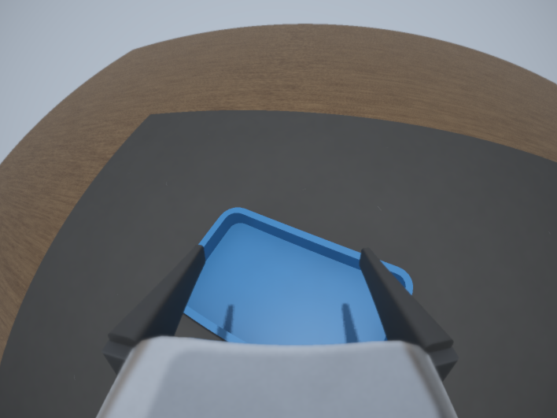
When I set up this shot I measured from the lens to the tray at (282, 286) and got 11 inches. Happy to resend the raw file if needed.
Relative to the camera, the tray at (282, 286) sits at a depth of 11 inches.
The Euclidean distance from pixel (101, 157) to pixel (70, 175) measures 14.9 inches.
